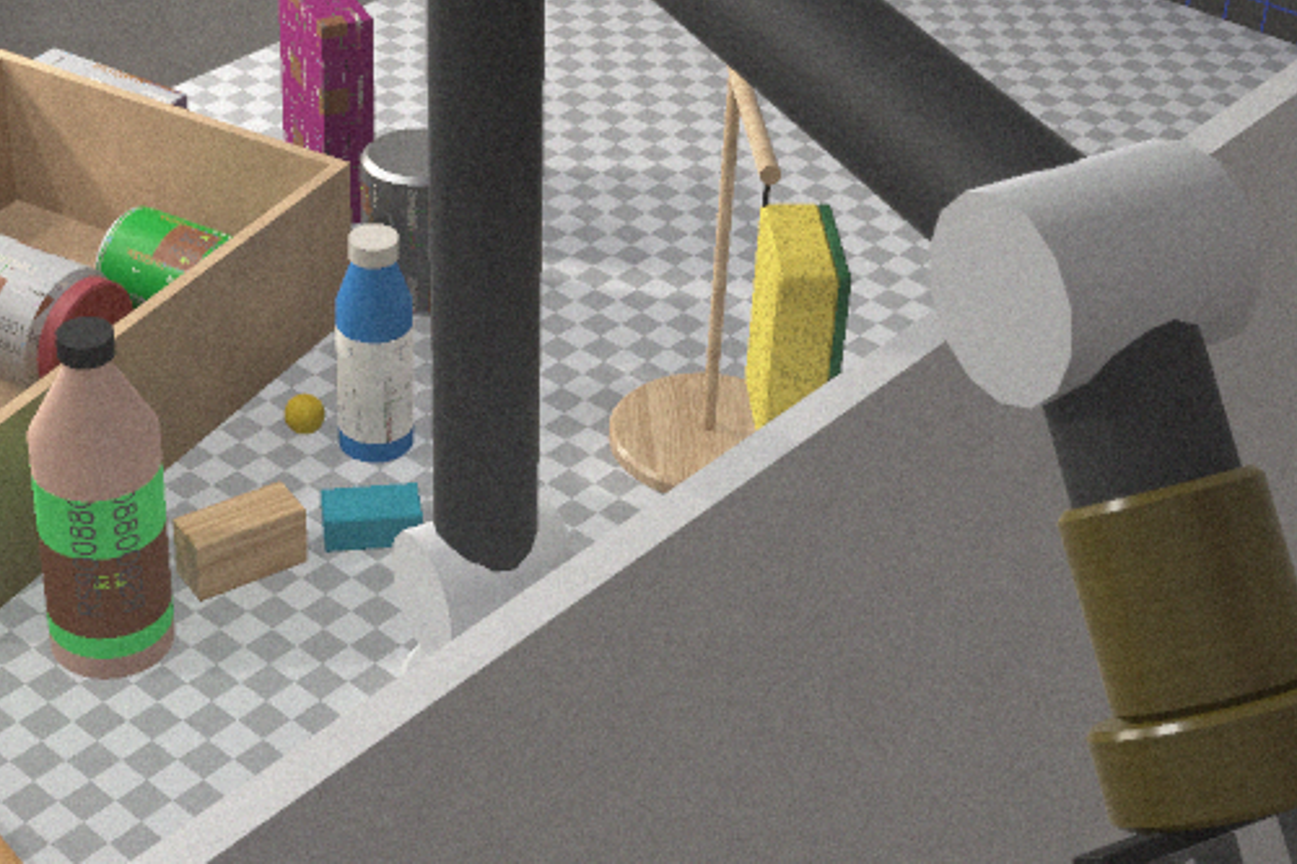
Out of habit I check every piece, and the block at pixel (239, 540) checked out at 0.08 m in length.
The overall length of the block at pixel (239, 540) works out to 0.08 m.
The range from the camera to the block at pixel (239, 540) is 1.39 m.
